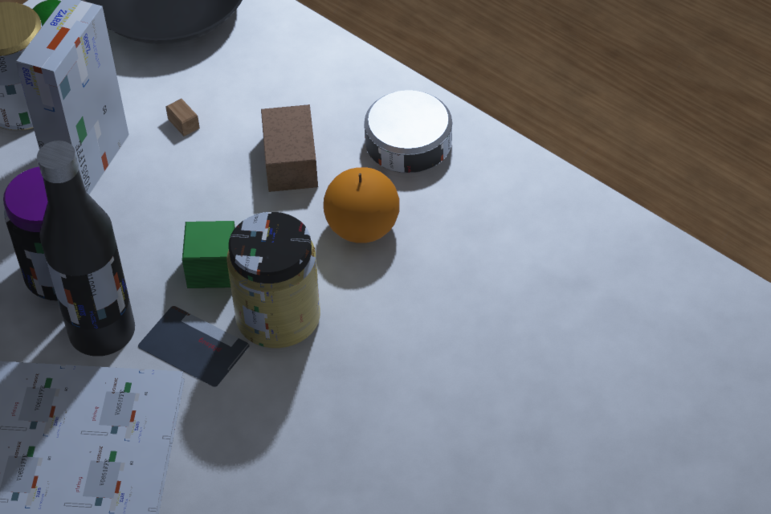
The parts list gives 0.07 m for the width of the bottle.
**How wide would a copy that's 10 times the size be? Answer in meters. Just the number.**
0.7

